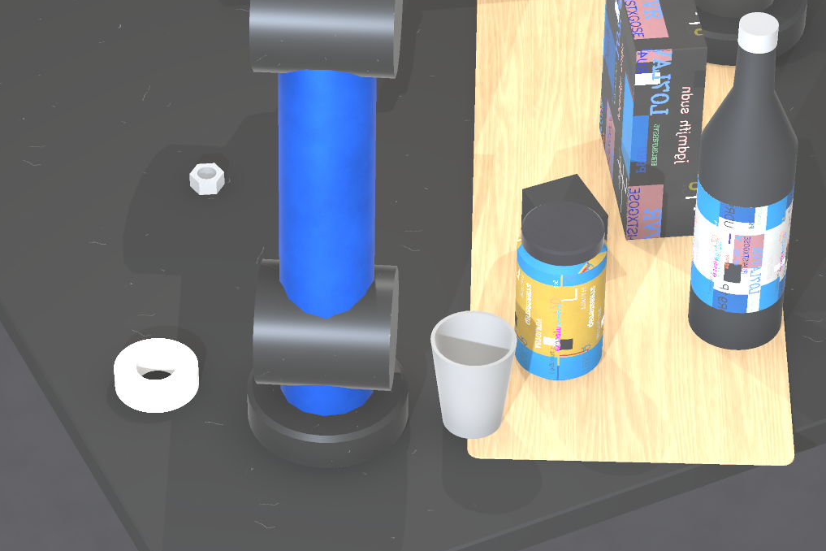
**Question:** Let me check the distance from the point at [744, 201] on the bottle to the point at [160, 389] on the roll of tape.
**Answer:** 0.48m

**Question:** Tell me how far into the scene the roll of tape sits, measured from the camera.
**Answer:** 2.83m

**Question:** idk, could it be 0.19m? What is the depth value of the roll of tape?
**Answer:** 2.83m

